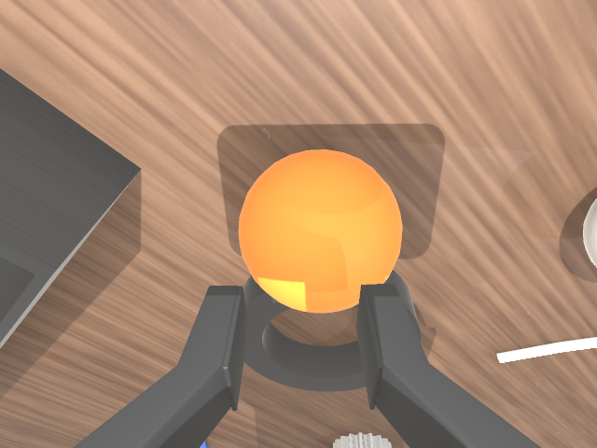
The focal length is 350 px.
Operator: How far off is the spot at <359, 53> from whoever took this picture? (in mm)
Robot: approximately 136 millimetres
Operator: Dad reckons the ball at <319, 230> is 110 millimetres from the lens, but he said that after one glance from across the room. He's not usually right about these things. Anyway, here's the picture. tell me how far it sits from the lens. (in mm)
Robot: approximately 114 millimetres
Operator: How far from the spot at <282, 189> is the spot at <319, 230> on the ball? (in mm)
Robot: approximately 20 millimetres
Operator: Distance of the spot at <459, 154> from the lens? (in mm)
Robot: approximately 159 millimetres
